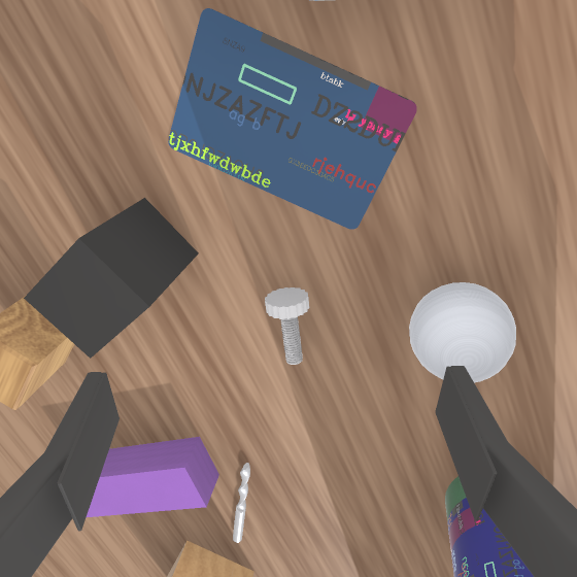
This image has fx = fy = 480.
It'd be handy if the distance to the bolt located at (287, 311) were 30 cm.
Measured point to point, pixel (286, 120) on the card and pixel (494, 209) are 8.7 cm apart.
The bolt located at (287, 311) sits 20.1 cm from the camera.
